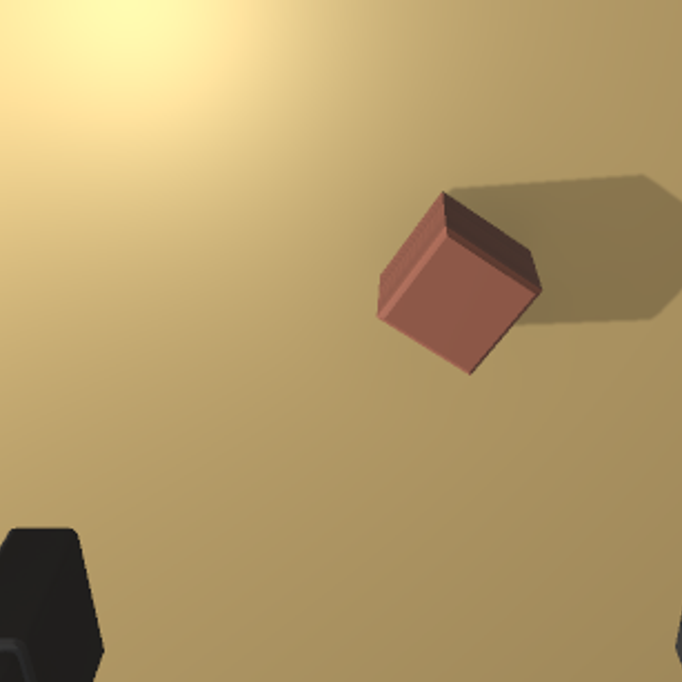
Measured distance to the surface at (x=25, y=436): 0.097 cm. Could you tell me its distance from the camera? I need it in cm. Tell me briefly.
That 0.097 cm doesn't fit this picture. I'd estimate 27.2 cm.

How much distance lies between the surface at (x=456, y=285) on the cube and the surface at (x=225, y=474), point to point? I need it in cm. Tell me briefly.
Estimated: 10.6 cm.

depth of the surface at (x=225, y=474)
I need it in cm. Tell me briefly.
27.3 cm or so.

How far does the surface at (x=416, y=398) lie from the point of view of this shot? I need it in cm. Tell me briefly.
25.6 cm or so.

